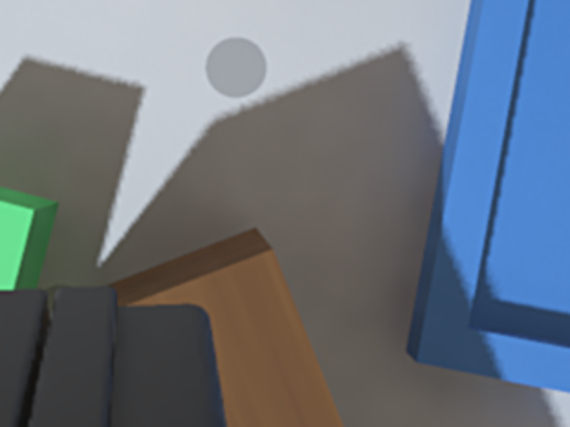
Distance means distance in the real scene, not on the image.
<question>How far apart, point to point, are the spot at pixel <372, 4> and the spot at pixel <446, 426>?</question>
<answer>Approx. 8.1 centimeters</answer>
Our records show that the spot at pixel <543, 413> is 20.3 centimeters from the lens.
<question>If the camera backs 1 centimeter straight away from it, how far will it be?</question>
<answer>21.3 centimeters</answer>
